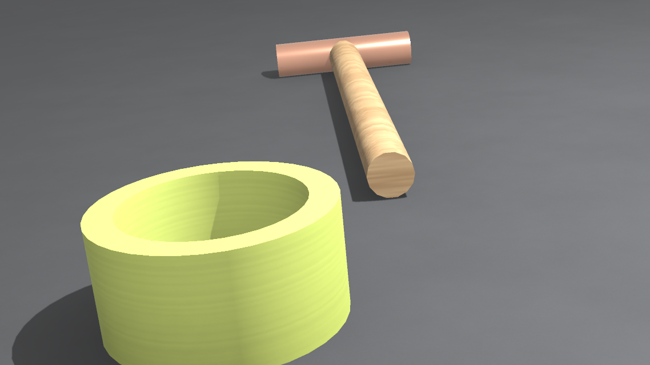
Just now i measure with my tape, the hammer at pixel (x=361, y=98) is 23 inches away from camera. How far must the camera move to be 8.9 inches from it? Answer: 14.1 inches
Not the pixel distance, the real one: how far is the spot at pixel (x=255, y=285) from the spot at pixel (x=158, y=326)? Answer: 1.5 inches
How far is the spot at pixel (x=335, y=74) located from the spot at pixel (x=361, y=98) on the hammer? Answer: 4.7 inches
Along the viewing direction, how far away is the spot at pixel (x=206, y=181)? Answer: 15.7 inches
